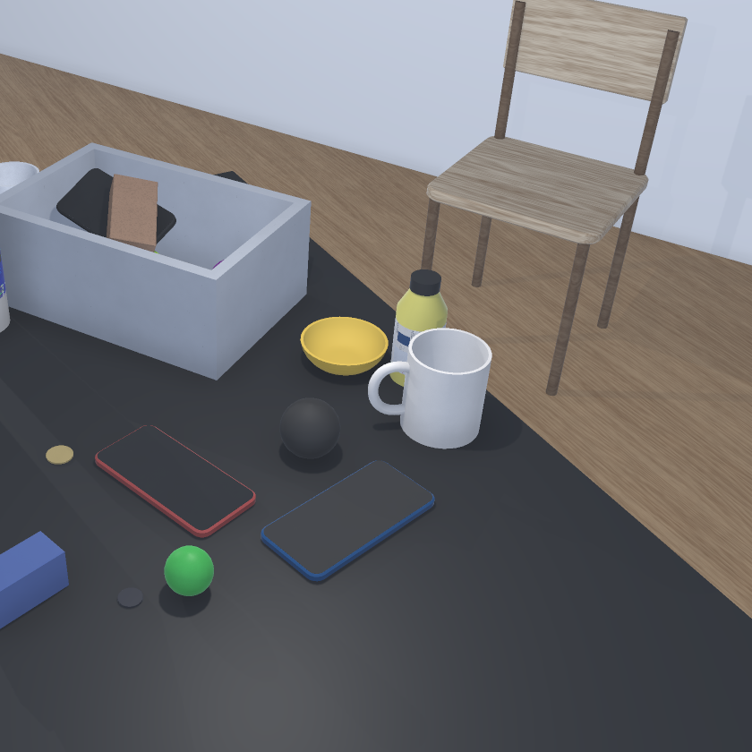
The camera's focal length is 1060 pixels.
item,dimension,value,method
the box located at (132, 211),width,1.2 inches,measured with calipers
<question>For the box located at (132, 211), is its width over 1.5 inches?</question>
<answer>nope</answer>
